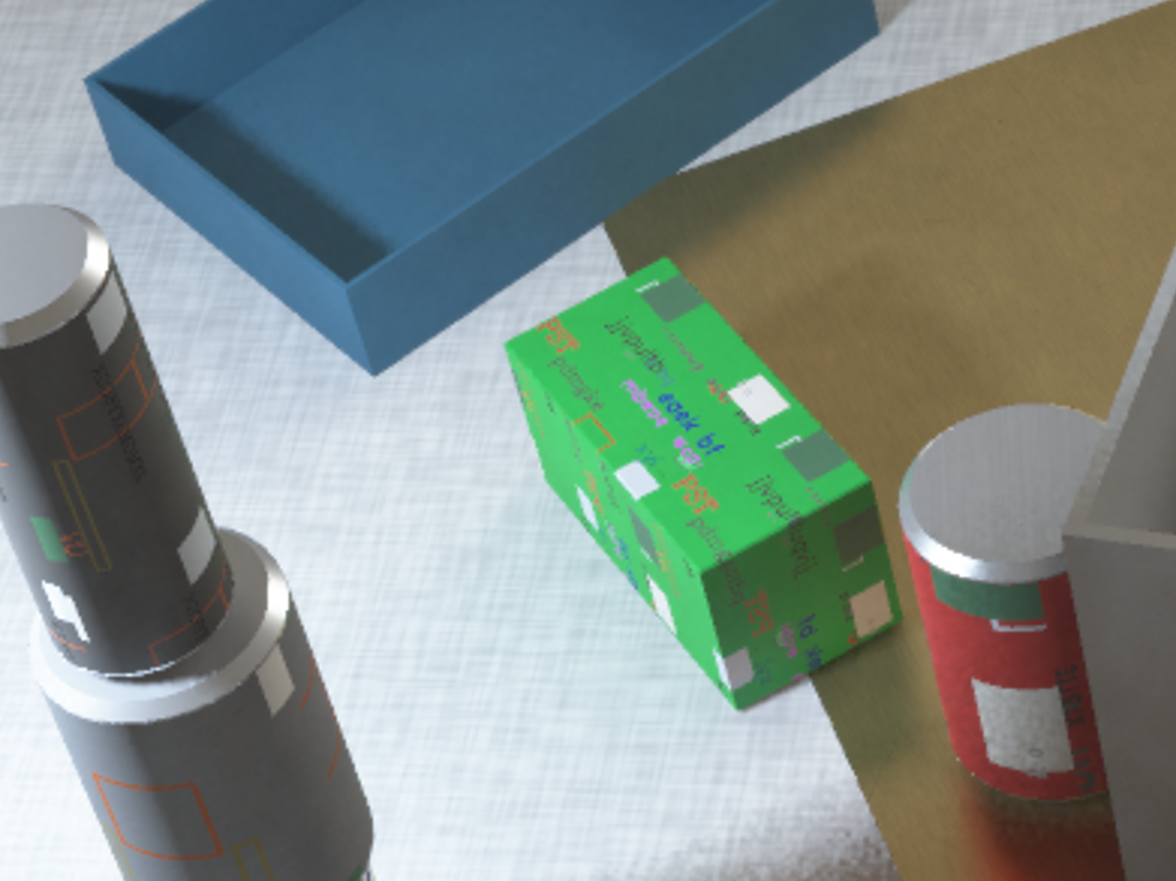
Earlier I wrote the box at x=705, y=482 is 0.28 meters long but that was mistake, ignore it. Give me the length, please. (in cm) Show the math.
Depth ~ 151.7 cm
Endpoints: (567, 310), (847, 648)
Size in pixels = sqrt((847 - 567)**2 + (648 - 310)**2) = 439 px
Focal length ~ 4600 px
Actual size = depth * size in pixels / focal length = 151.7 * 439 / 4600 = 14.5 cm
